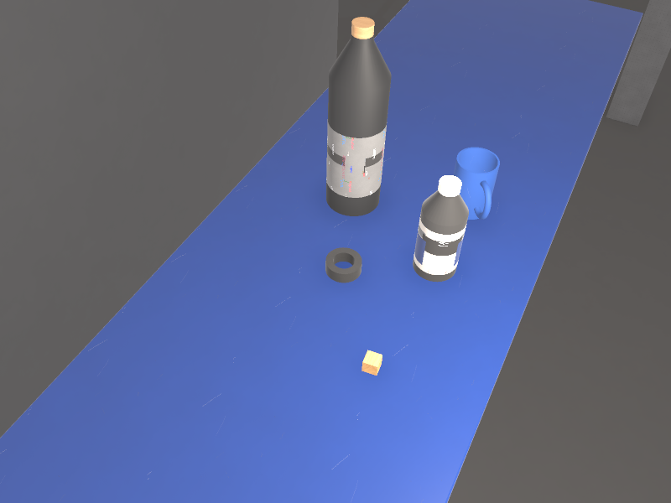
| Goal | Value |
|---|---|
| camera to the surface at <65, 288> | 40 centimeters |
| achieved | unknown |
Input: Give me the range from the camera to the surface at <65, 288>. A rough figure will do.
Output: That's 131 centimeters.
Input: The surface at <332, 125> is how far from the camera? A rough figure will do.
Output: The surface at <332, 125> sits about 100 centimeters away.
